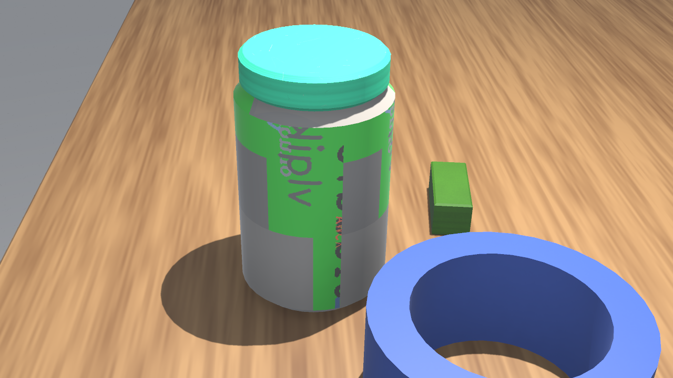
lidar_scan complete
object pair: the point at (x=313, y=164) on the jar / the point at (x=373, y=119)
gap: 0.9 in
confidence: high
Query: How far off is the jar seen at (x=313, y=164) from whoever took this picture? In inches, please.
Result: 9.7 in
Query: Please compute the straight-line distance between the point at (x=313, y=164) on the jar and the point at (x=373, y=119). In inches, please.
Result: 0.9 in
